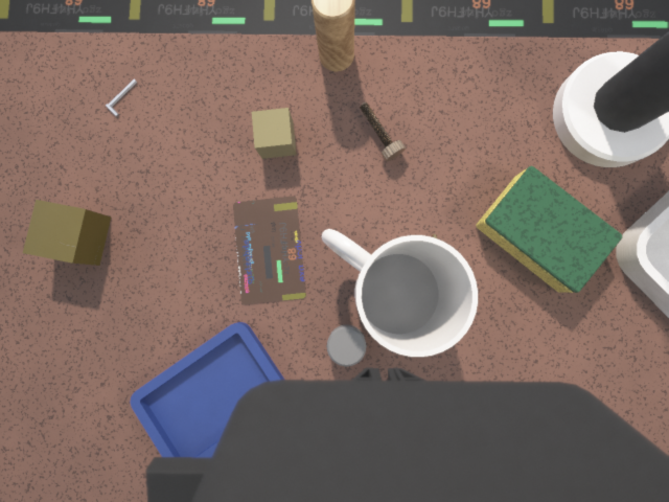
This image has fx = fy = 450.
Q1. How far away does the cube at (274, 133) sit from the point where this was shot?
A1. Roughly 353 millimetres from the viewpoint.

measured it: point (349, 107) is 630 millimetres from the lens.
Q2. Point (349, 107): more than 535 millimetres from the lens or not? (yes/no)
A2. Yes

